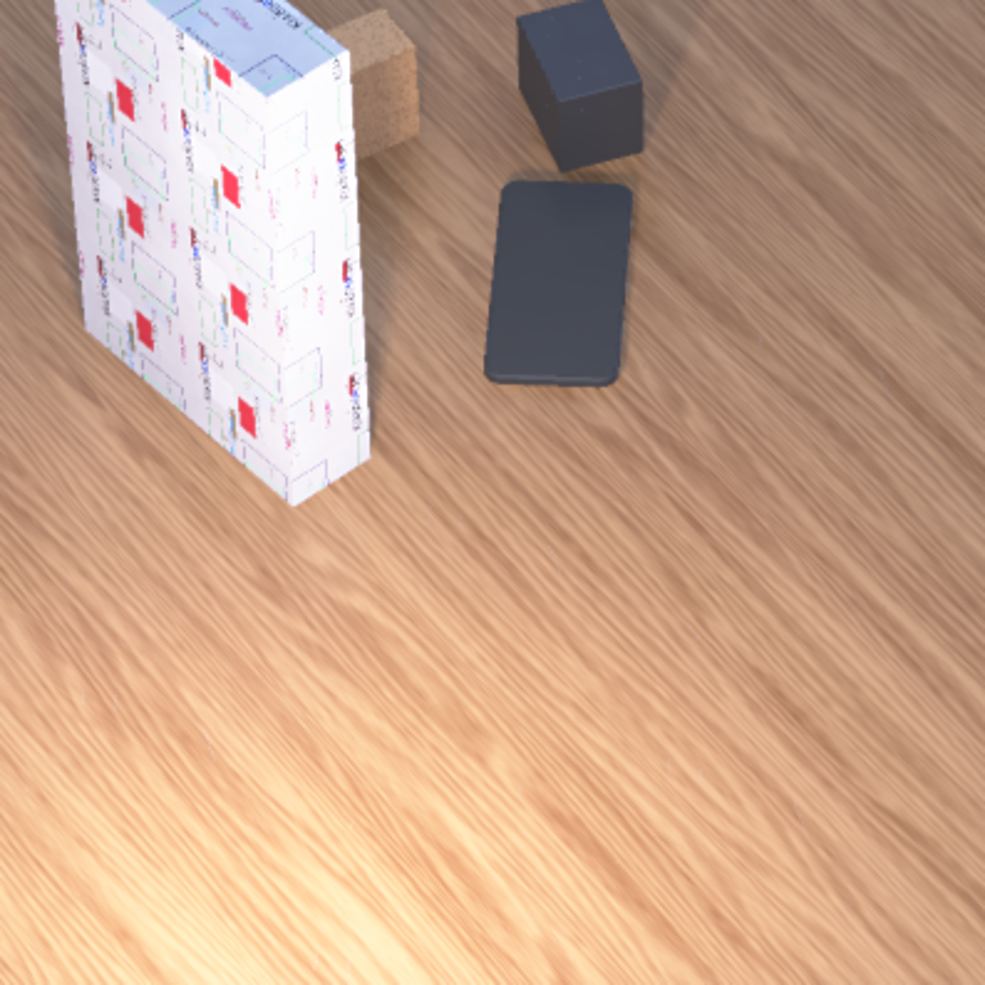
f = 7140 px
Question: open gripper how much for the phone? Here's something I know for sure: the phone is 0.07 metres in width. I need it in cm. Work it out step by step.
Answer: Real size = 7.0 cm (from the question)
Answer: 7.0 cm
